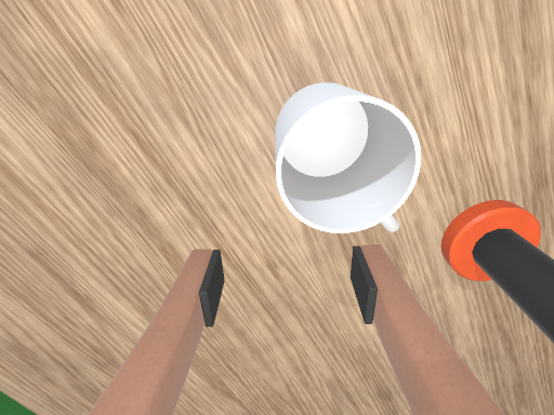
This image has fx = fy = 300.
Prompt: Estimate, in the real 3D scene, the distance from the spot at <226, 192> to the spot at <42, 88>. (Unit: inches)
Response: 6.9

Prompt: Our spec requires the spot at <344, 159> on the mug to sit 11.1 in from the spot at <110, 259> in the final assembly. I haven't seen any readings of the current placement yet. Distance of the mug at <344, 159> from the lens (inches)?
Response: 10.9

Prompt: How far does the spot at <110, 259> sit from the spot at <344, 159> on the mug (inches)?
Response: 10.6

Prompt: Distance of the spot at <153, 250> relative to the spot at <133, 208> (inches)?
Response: 2

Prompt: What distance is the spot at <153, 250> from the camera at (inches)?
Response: 12.7

